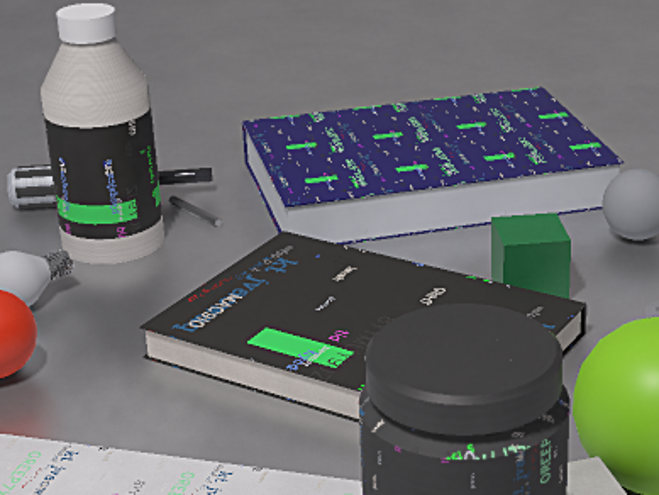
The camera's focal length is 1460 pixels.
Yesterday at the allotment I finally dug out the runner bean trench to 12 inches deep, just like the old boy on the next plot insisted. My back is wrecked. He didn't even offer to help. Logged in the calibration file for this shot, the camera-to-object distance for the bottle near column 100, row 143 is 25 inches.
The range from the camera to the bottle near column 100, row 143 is 25 inches.
